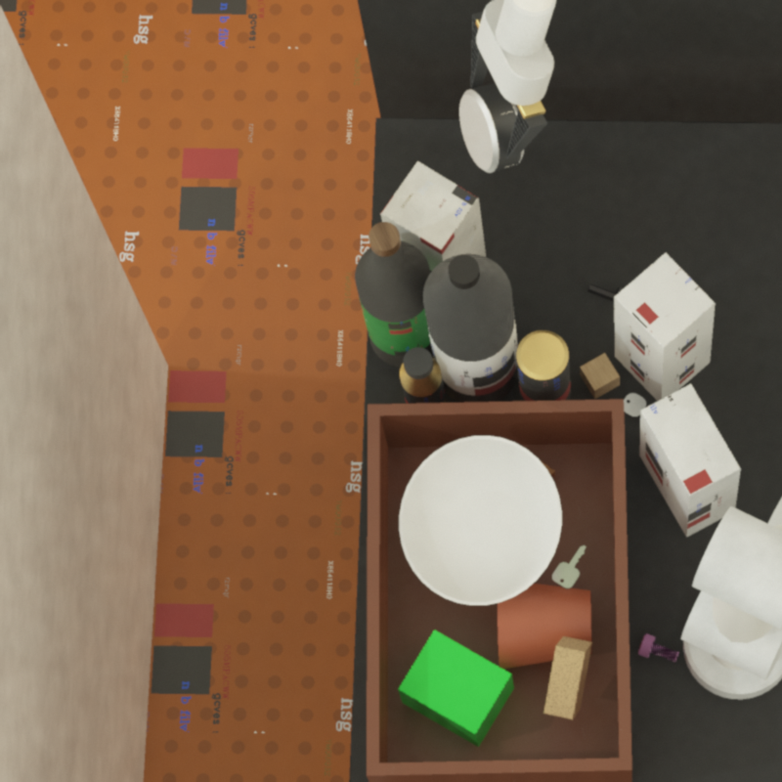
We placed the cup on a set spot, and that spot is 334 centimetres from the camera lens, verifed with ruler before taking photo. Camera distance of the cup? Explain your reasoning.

Depth = 334.0 cm (from the question)
No estimate is needed, so the answer is 334.0 cm.
